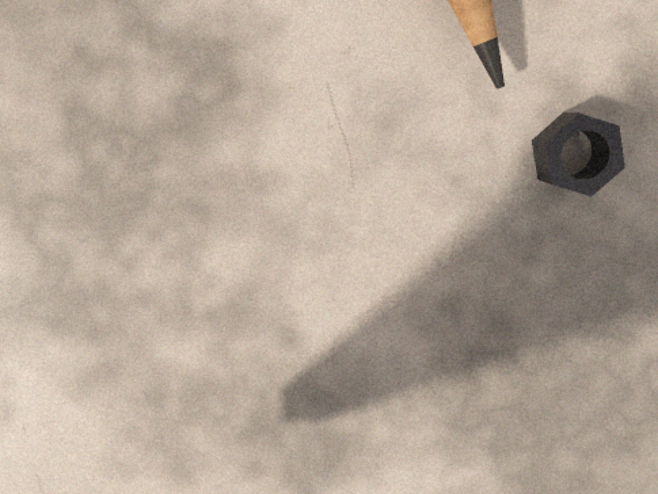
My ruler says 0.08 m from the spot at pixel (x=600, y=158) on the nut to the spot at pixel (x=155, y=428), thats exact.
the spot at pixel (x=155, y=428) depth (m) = 0.104
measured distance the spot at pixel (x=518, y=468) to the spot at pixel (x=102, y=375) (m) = 0.07
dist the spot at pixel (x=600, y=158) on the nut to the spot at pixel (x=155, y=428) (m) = 0.08
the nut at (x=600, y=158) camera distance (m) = 0.095
